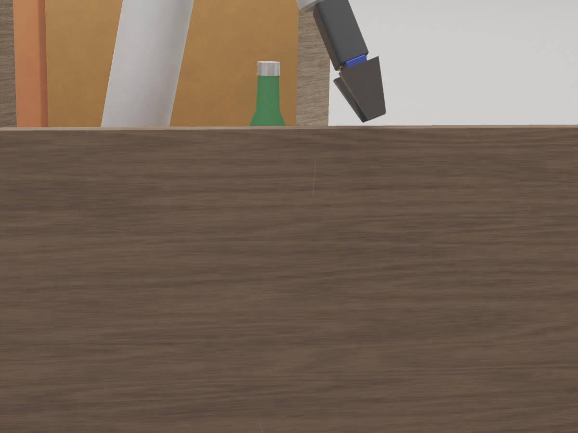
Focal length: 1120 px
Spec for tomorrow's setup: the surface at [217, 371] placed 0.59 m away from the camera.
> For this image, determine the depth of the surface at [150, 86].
Approximately 1.125 m.
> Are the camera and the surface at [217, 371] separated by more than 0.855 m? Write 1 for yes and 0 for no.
1
